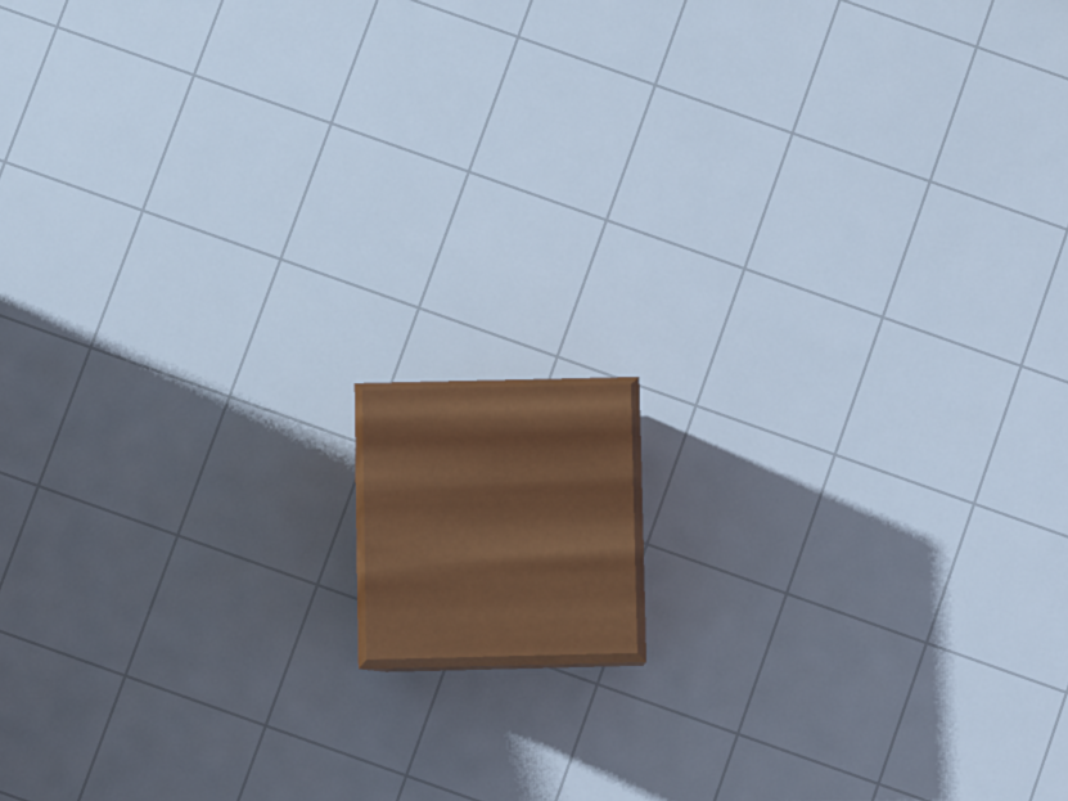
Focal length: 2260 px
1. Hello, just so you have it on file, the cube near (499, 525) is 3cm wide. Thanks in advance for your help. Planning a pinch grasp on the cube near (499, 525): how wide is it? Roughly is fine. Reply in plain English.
You said it's 3cm.
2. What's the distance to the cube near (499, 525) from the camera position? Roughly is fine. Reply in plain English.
24cm from the camera.
